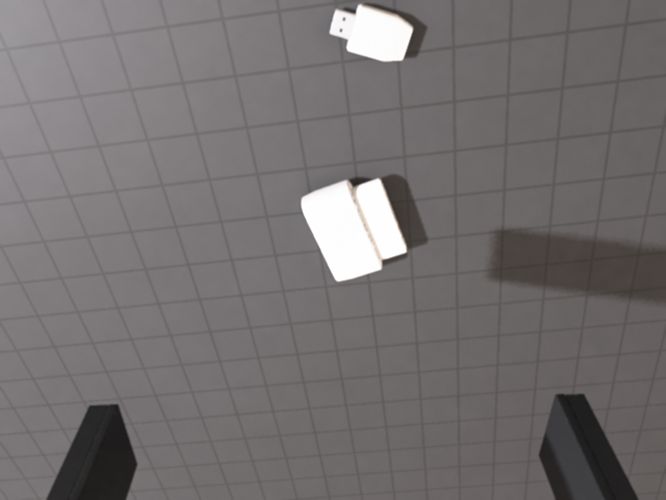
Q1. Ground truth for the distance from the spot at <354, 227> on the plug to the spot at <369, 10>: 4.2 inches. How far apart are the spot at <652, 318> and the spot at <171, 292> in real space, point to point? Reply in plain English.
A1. In the real scene, the spot at <652, 318> and the spot at <171, 292> are separated by 11.9 inches, point to point.

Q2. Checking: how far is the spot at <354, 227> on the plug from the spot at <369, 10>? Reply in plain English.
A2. The Euclidean distance from the spot at <354, 227> on the plug to the spot at <369, 10> measures 4.2 inches.

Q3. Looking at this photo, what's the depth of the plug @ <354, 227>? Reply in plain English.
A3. Seen from the camera, the plug @ <354, 227> lies at a depth of 11.8 inches.

